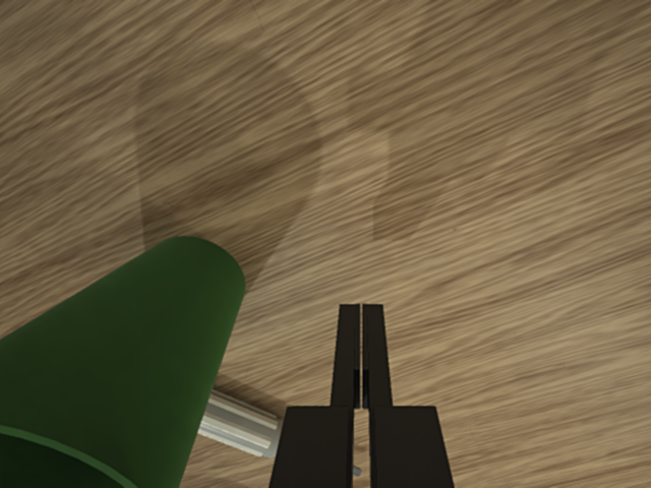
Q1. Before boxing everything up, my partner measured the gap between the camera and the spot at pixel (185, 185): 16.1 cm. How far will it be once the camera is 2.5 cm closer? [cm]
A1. 13.6 cm

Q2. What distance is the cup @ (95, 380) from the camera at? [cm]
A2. About 9.2 cm

